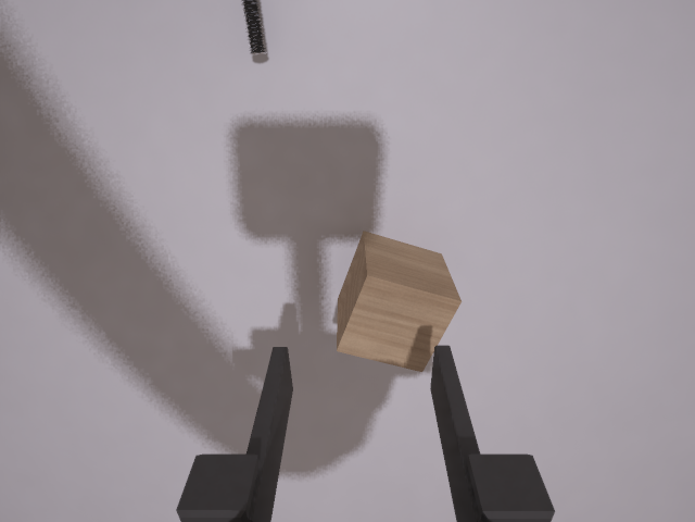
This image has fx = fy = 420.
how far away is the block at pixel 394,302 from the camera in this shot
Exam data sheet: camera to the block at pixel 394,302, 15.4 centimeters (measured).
15.4 centimeters
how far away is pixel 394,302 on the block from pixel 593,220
9.6 centimeters
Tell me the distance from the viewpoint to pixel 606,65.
14.9 centimeters
